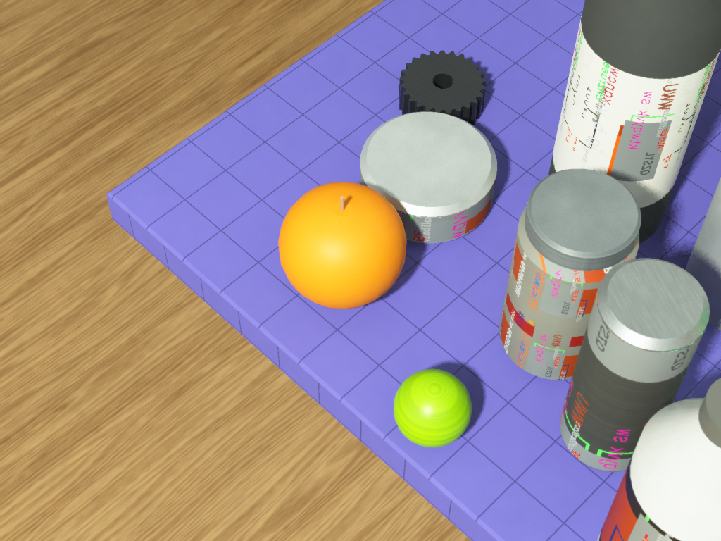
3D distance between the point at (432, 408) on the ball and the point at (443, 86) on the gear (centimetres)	26.5
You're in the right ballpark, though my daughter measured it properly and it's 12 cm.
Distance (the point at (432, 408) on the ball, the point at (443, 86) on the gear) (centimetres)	12
